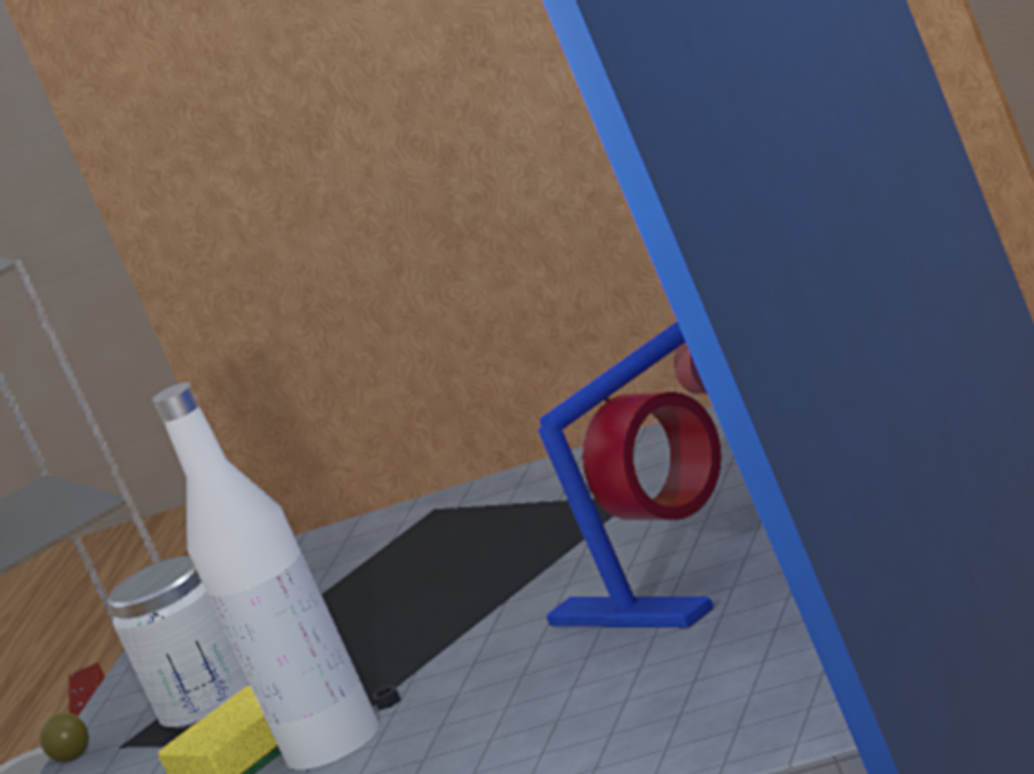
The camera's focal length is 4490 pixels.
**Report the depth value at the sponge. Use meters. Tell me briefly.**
That's 3.38 m.

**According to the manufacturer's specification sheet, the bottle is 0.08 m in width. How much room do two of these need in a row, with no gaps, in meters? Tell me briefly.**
It works out to 0.16 m.

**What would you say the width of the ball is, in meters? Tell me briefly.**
0.04 m wide.

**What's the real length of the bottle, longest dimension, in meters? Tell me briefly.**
0.32 m end to end.

